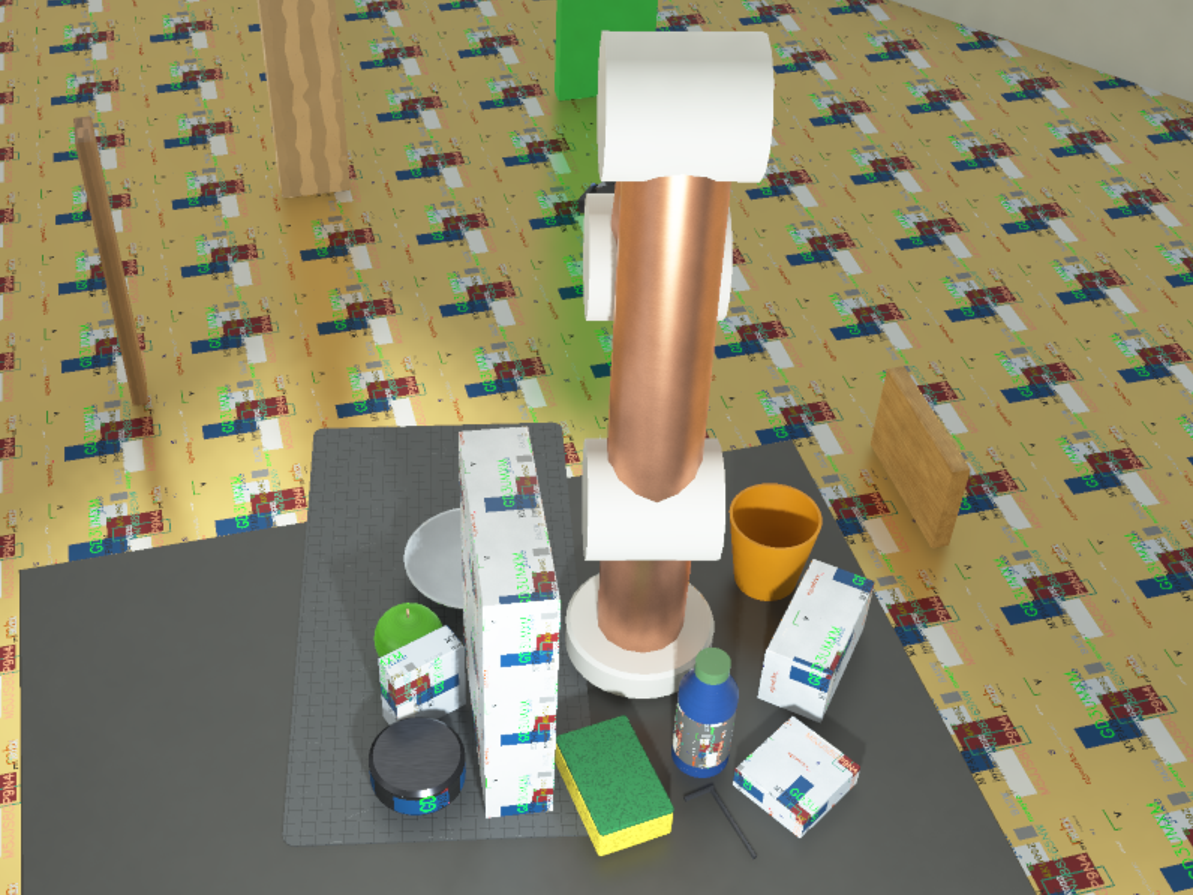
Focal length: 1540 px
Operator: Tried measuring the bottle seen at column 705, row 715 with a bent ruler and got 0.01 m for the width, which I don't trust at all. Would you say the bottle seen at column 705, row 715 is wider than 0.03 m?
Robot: Yes
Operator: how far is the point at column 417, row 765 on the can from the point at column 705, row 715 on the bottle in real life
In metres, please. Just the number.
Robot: 0.25
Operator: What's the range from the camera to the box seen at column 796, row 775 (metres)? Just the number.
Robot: 1.36
